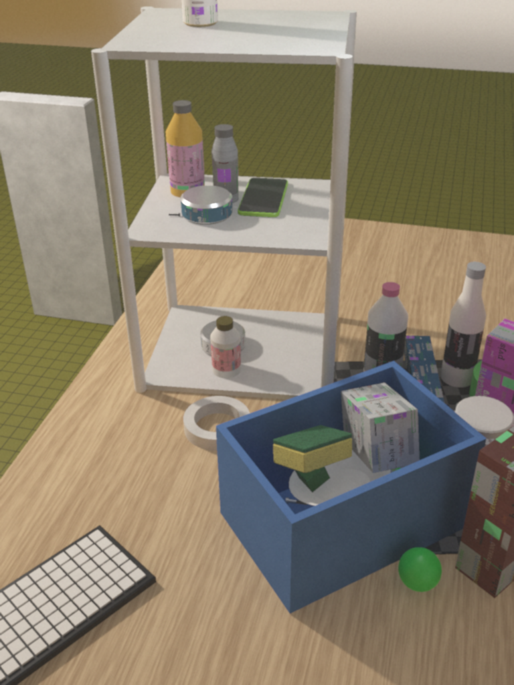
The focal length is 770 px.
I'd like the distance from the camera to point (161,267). About 176 centimeters from the camera.
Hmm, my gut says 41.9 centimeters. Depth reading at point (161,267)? Looks like 176 centimeters.
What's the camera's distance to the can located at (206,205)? Somewhere near 124.1 centimeters.
